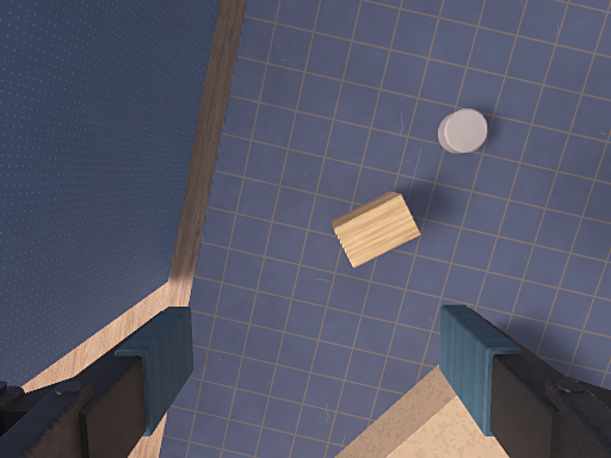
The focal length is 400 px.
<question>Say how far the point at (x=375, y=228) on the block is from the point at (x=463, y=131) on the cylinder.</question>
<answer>About 105 millimeters</answer>
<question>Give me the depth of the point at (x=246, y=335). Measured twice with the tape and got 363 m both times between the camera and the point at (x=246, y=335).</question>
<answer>363 m can't be right. It looks like about 363 millimeters.</answer>
